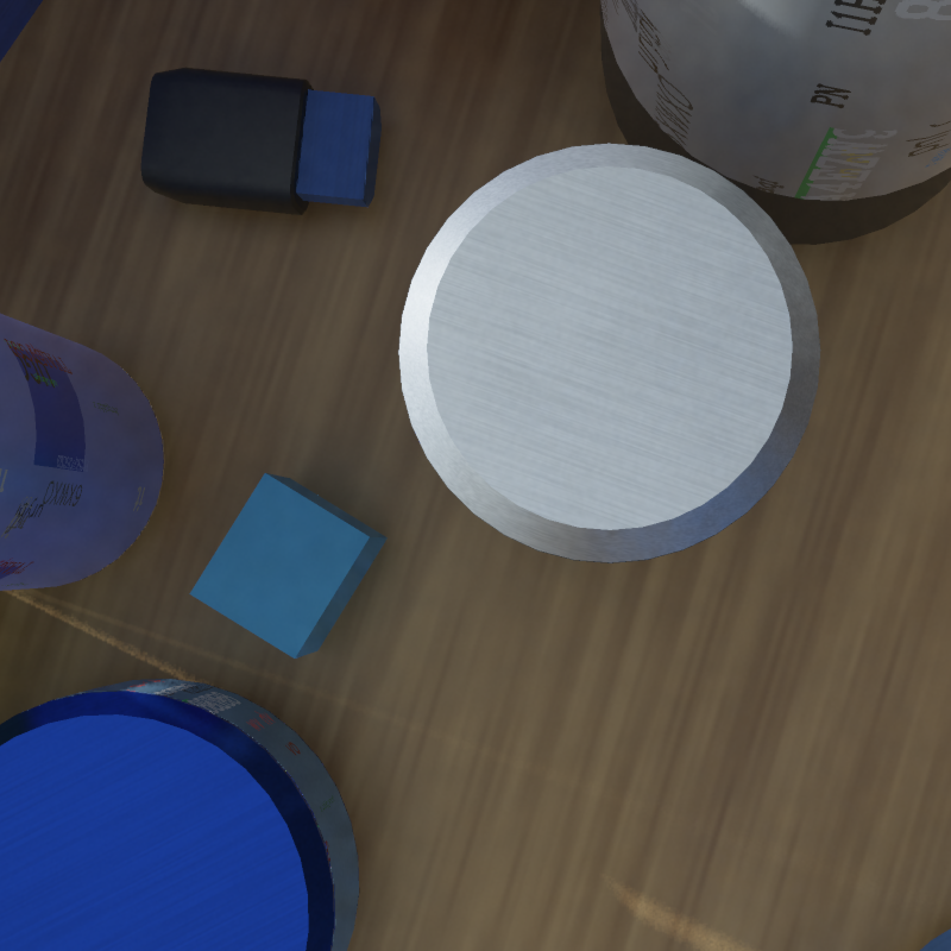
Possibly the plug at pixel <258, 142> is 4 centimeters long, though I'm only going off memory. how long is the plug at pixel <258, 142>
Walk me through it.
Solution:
Distance from the camera ≈ 29.9 cm
Endpoints: (145, 131), (378, 154)
Apparent size = √((378 − 145)² + (154 − 131)²) = 234 px
Focal length ≈ 1440 px
True size = distance from the camera × apparent size / focal length = 29.9 × 234 / 1440 = 4.9 cm
